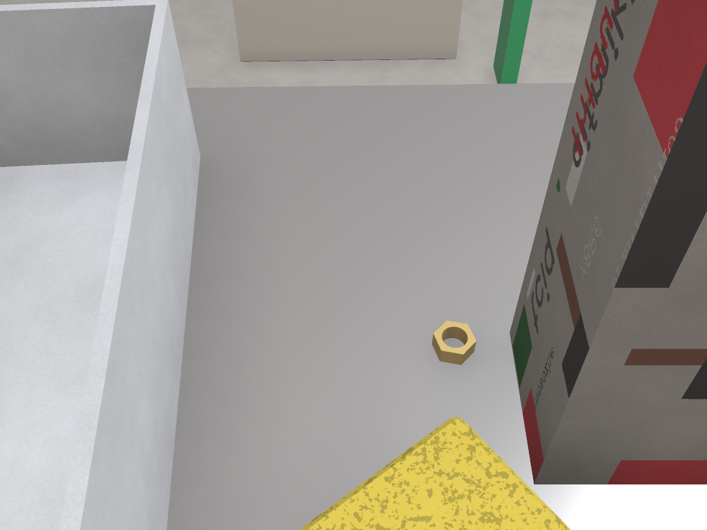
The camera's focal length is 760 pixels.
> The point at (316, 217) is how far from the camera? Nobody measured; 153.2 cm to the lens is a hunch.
around 30.7 cm
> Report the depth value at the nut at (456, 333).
around 26.6 cm
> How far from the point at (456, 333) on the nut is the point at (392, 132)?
around 11.4 cm
